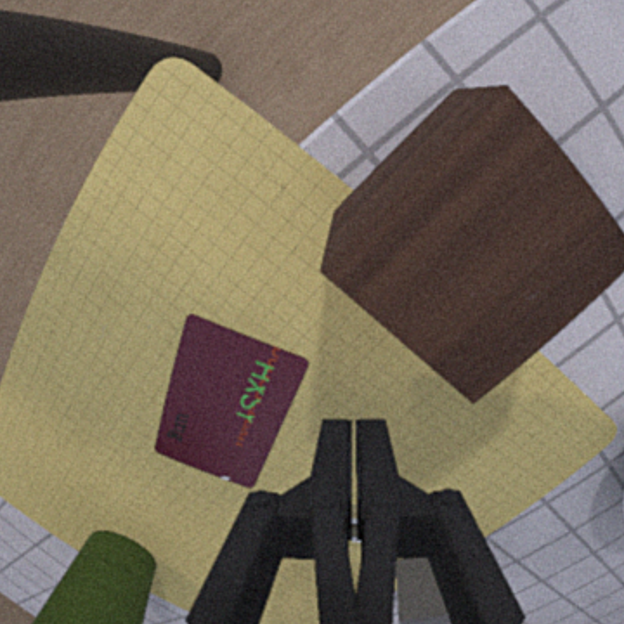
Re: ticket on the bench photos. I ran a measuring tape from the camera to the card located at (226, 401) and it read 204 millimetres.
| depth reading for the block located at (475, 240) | 102 millimetres. |
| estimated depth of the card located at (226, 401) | 204 millimetres. |
